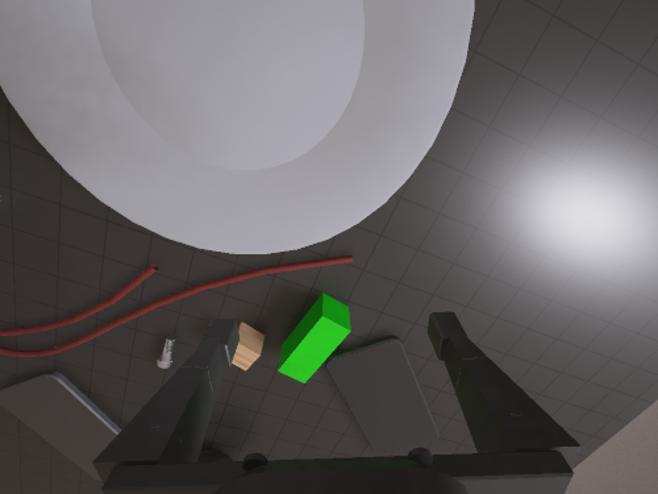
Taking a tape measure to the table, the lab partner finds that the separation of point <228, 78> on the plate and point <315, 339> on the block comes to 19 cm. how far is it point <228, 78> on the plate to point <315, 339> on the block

19 cm

